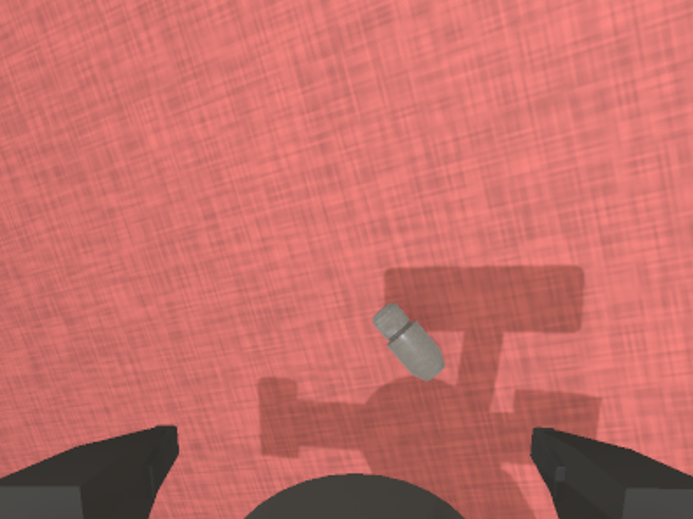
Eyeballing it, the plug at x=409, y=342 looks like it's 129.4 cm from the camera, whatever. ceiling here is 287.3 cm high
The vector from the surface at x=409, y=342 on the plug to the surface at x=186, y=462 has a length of 17.1 cm.
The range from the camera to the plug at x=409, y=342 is 25.5 cm.
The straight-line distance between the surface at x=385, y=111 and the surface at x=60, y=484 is 18.9 cm.
